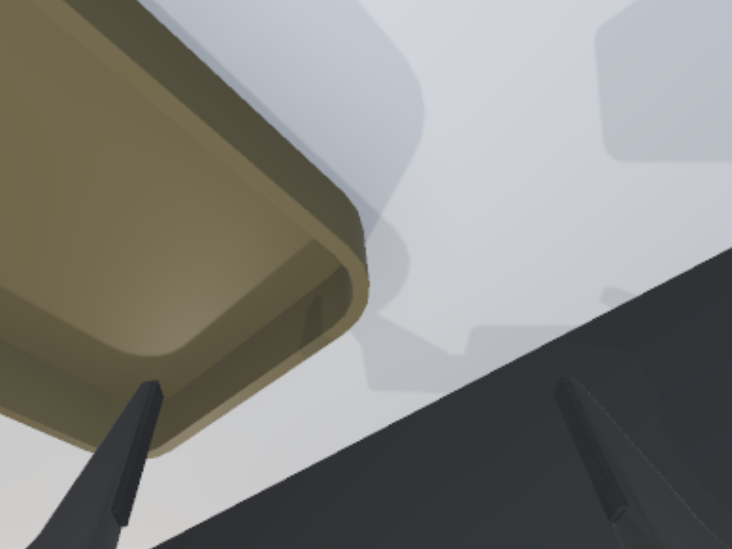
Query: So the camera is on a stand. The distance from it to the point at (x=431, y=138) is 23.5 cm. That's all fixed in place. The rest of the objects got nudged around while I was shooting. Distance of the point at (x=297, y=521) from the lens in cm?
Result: 96.1 cm
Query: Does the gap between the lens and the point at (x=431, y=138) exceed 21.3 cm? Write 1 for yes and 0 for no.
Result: 1
